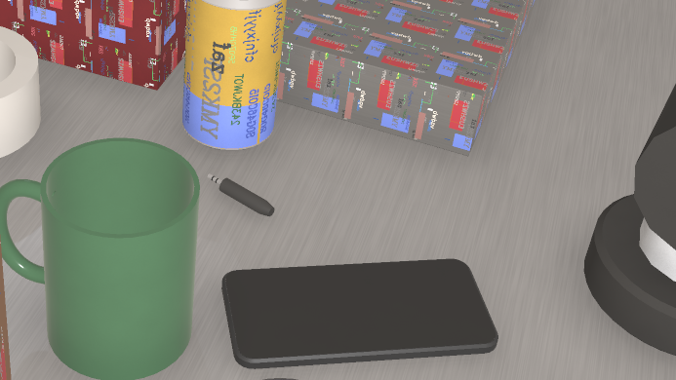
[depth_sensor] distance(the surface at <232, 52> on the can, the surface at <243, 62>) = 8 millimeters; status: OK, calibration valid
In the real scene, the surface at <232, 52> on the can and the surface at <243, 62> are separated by 8 millimeters, point to point.
